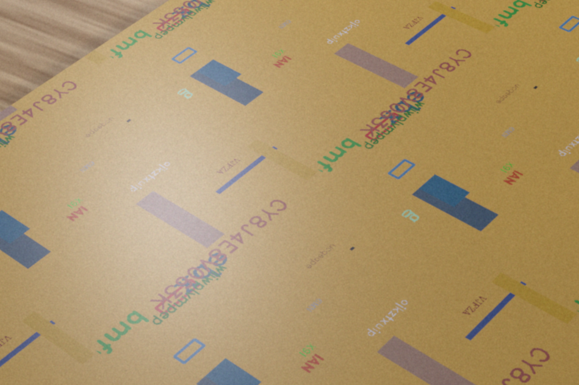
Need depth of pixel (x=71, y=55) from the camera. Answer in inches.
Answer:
21.6 in.
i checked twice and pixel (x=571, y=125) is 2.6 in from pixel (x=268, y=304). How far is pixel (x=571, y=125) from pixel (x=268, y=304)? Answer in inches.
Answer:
2.6 in.
